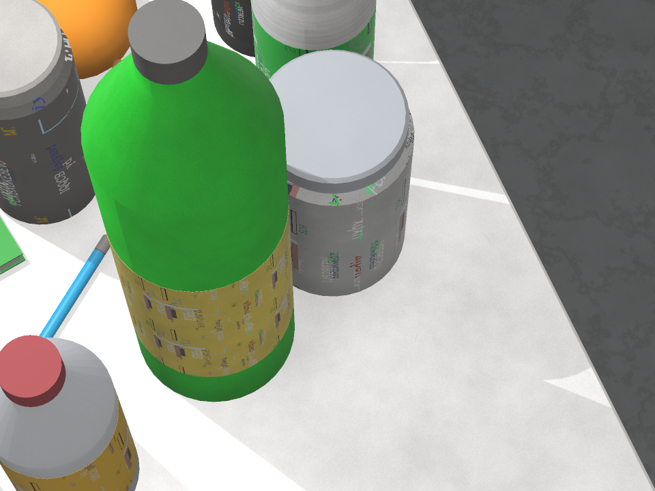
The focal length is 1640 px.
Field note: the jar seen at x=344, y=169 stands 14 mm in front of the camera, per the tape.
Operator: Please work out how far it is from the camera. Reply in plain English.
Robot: That 14 mm doesn't fit this picture. I'd estimate 801 mm.
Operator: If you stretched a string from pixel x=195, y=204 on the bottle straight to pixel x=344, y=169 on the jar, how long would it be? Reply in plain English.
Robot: Roughly 134 mm in a straight line.
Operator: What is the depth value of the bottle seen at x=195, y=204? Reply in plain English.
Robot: It's 685 mm away.
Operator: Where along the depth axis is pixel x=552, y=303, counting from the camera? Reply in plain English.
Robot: It's about 925 mm away.
